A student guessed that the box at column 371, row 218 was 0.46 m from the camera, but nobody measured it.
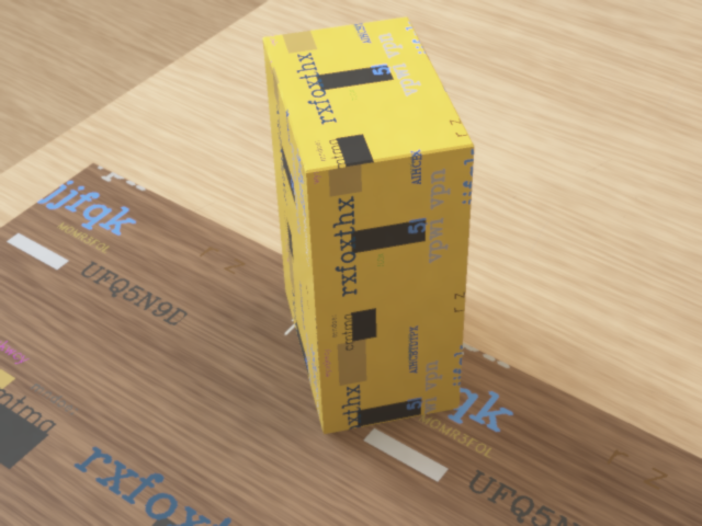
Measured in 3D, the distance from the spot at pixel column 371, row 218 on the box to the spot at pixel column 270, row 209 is 0.203 m.
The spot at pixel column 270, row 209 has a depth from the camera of 0.615 m.
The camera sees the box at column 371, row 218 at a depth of 0.42 m.
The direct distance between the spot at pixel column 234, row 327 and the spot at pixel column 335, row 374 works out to 0.092 m.
